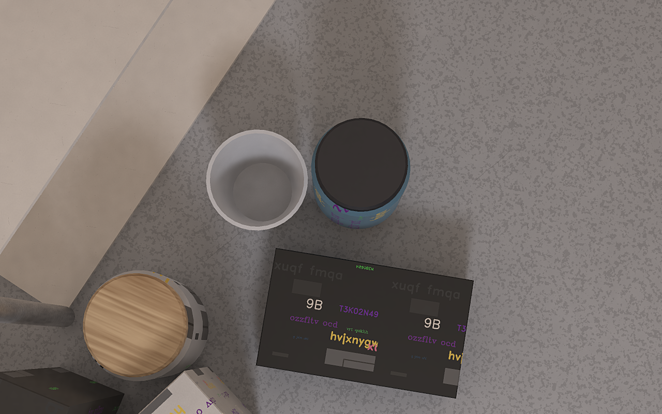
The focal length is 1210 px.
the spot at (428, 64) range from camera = 105 centimeters.
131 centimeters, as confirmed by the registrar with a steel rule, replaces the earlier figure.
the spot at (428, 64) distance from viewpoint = 131 centimeters.
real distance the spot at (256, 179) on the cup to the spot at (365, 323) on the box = 20 centimeters.
